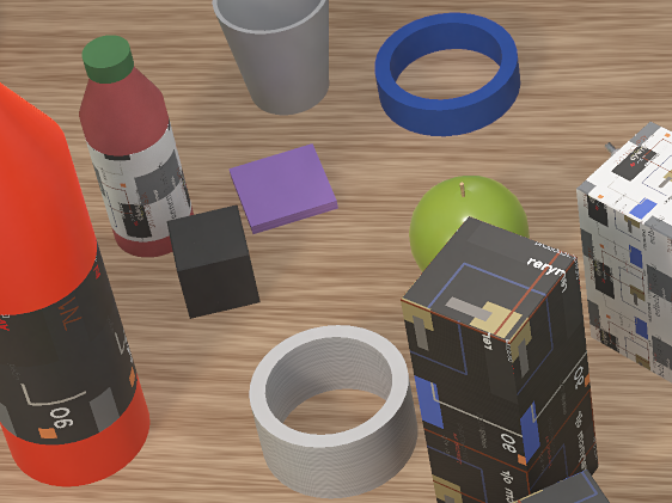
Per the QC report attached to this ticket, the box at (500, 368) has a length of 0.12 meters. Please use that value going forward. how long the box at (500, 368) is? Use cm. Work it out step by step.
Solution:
True size = 12.0 cm (your figure)
No estimate is needed, so the answer is 12.0 cm.
